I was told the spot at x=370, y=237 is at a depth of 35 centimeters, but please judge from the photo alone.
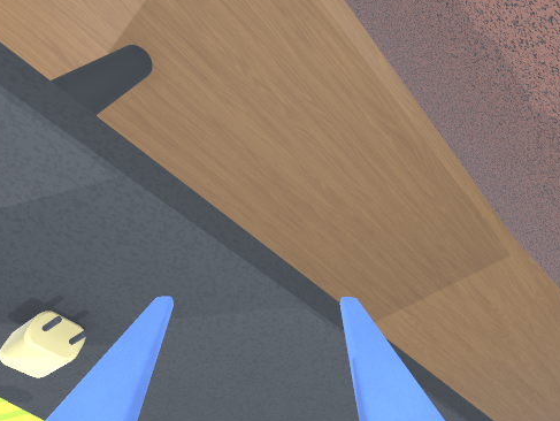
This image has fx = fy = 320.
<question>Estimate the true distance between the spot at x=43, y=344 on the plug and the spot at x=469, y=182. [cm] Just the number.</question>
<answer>123.3</answer>
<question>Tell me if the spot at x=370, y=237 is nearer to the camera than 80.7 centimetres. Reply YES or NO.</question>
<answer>NO</answer>
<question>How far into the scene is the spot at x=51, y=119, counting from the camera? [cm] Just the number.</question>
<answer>14.6</answer>
